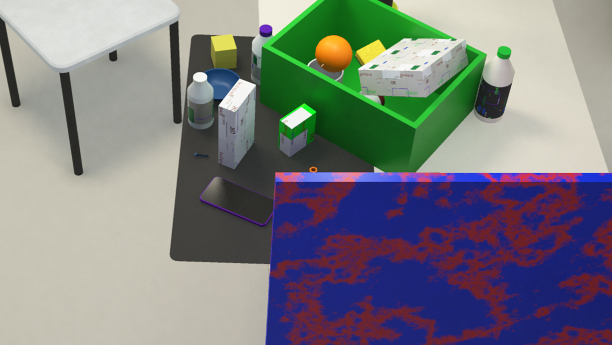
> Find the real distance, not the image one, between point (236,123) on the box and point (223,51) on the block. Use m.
Roughly 0.33m.
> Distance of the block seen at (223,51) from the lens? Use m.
Roughly 2.49m.
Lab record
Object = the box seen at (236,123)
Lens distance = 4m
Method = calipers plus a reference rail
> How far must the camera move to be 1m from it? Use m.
3m.
